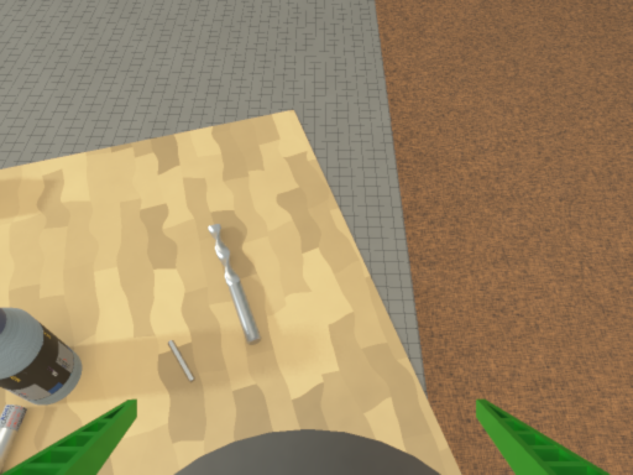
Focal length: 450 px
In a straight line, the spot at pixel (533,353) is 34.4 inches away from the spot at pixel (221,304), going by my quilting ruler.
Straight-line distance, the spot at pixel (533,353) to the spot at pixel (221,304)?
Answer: 34.4 inches.
